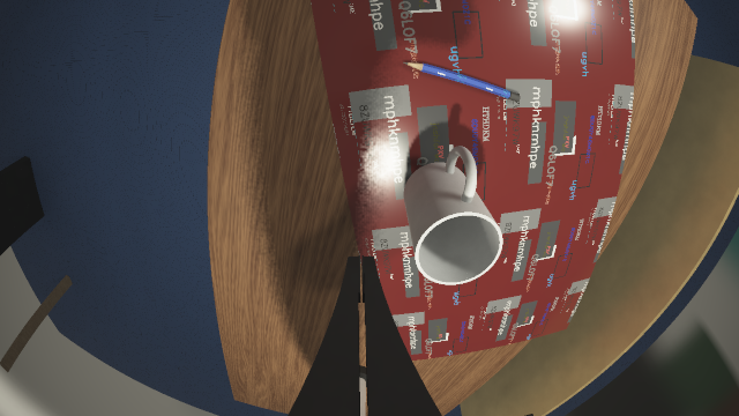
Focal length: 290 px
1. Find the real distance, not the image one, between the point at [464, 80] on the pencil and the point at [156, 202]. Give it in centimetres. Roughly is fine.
169 cm.
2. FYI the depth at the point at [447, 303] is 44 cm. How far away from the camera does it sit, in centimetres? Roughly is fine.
44 cm.
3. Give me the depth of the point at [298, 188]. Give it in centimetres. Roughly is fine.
34 cm.
